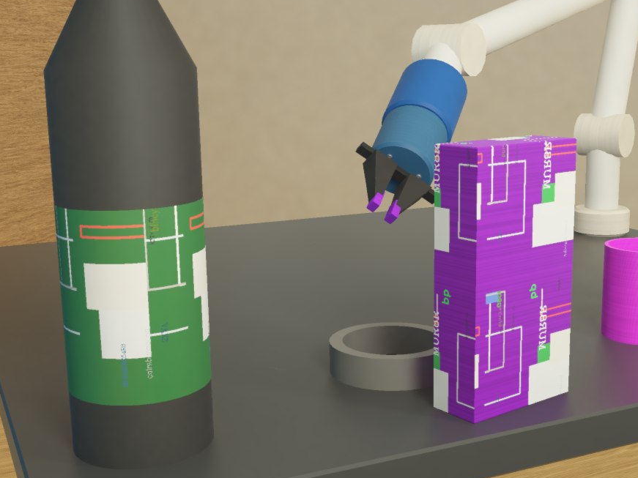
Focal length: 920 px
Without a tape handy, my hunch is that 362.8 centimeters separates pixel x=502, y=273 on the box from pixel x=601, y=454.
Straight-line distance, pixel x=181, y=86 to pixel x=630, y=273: 41.9 centimeters.
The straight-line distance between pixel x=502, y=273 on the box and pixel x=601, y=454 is 191 centimeters.
